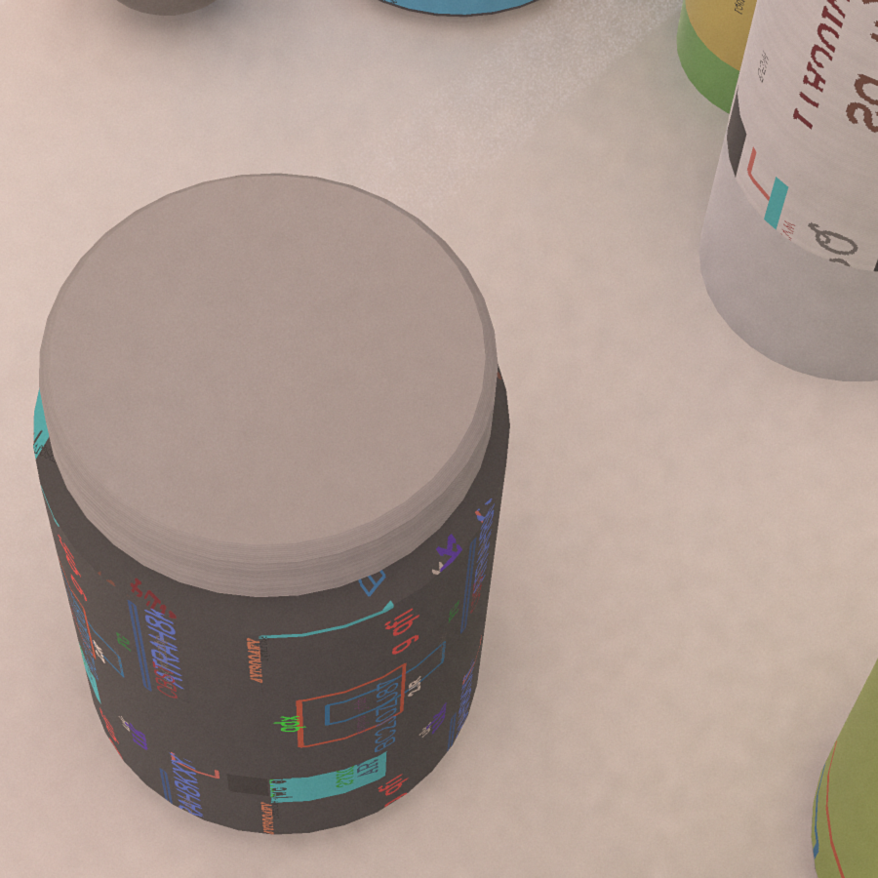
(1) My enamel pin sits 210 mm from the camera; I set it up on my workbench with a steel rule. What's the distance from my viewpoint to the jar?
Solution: Its depth is about 321 mm.
